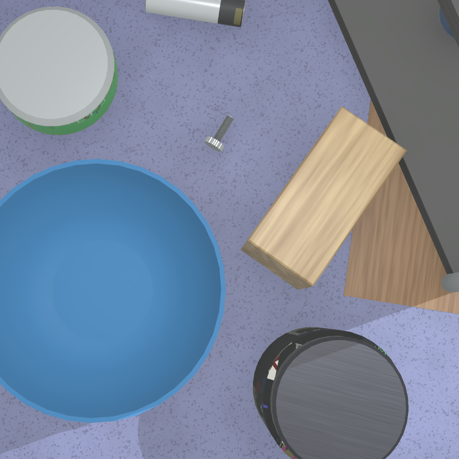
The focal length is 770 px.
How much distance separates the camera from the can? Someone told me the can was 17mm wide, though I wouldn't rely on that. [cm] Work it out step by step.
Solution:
Real span ≈ 8.4 cm
Opposite edges: (10, 110), (102, 29)
Span in pixels = √((102 − 10)² + (110 − 29)²) = 123 px
Distance from the camera = focal length × real span ÷ span in pixels = 770 × 8.4 ÷ 123 = 52.6 cm
